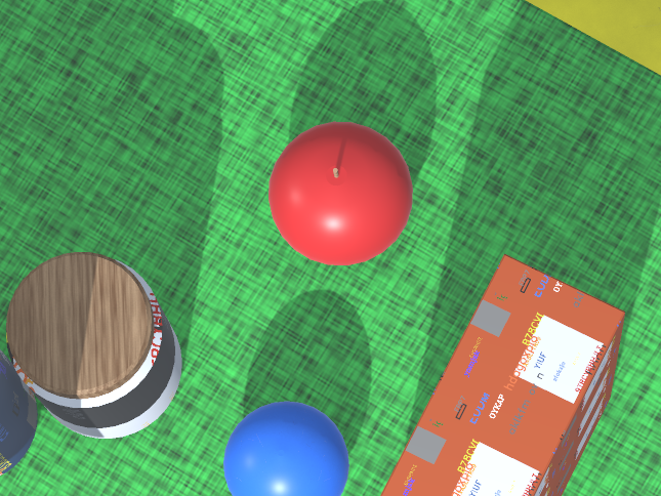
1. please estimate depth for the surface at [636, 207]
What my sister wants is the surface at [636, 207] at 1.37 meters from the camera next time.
Along the camera's viewing axis, the surface at [636, 207] is 1.51 meters out.
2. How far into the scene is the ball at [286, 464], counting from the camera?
The ball at [286, 464] has a depth from the camera of 1.42 meters.
